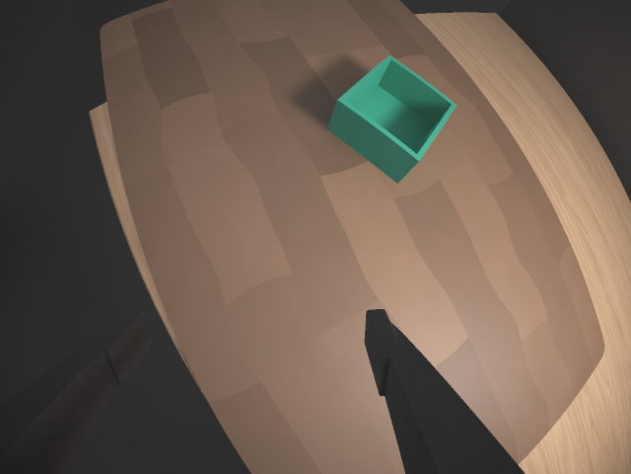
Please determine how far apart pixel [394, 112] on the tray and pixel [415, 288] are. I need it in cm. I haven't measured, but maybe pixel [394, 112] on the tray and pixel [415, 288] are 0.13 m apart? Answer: 17.7 centimetres
